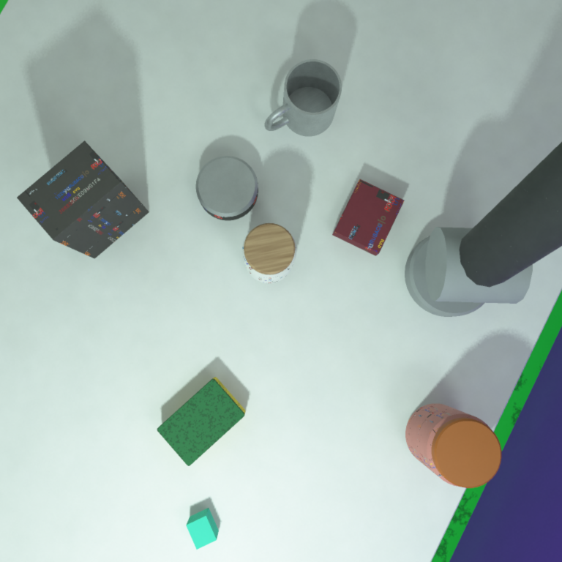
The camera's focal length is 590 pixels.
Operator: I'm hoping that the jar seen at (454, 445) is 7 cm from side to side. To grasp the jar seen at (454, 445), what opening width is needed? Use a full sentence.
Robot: Measured across, the jar seen at (454, 445) comes to 8.1 cm.
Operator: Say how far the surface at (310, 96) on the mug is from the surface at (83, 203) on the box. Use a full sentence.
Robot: A straight line from the surface at (310, 96) on the mug to the surface at (83, 203) on the box would be 36.8 cm long.
